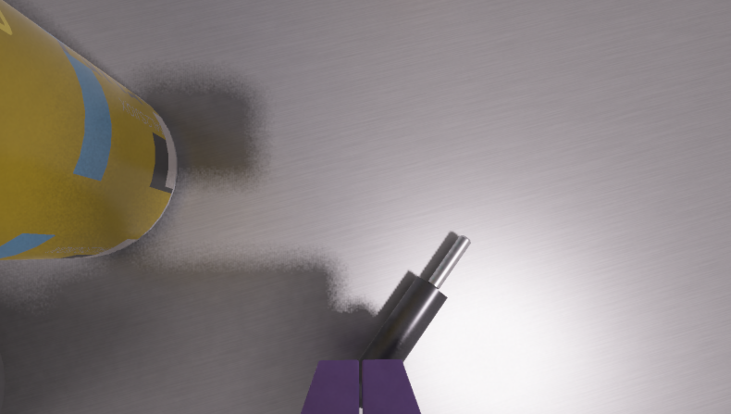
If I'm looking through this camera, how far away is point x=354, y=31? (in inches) 5.3 inches
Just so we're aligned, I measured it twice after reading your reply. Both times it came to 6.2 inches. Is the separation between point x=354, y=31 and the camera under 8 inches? yes
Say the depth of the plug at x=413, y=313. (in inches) 5.3 inches
